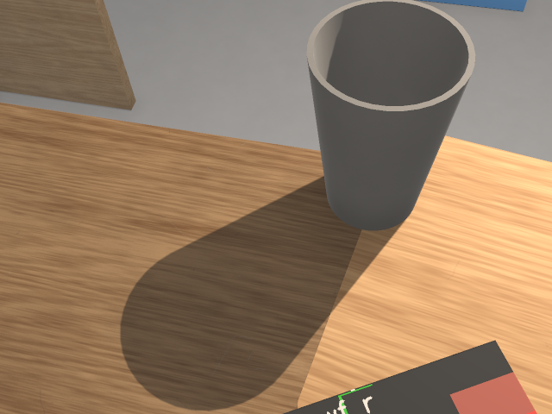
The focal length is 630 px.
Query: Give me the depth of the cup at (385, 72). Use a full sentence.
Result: The camera sees the cup at (385, 72) at a depth of 13.7 in.
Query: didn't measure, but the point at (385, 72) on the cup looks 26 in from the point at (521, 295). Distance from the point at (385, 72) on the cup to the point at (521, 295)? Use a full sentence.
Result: Measured point to point, the point at (385, 72) on the cup and the point at (521, 295) are 5.7 in apart.
